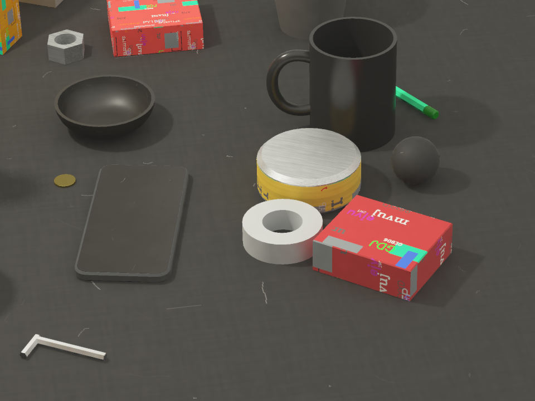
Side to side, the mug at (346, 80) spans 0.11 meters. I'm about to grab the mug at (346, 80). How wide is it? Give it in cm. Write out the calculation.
Actual span ≈ 11.0 cm (from the question)
So the width is 11.0 cm.
